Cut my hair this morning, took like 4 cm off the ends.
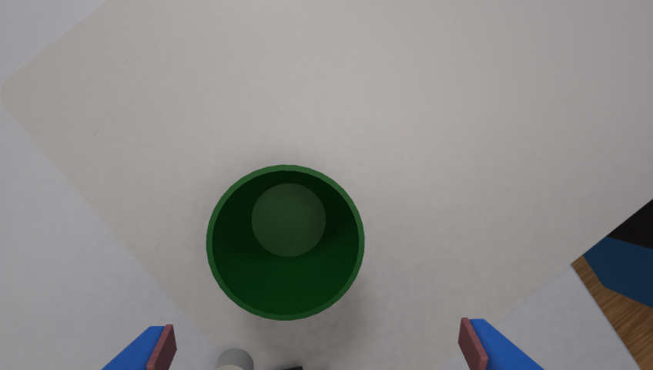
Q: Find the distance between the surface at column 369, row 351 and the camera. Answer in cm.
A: around 30.9cm
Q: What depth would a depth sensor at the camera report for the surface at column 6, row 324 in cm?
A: around 29.1cm
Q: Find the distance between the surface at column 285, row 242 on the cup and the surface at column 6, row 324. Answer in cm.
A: around 20.1cm
